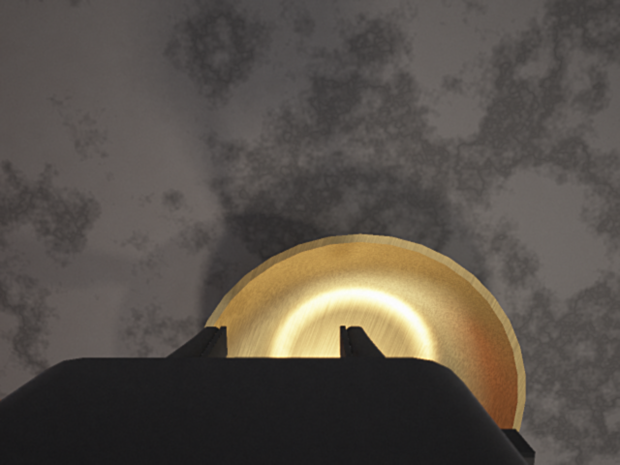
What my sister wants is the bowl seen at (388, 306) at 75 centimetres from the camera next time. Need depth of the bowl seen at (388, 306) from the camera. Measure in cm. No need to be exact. 15 centimetres.
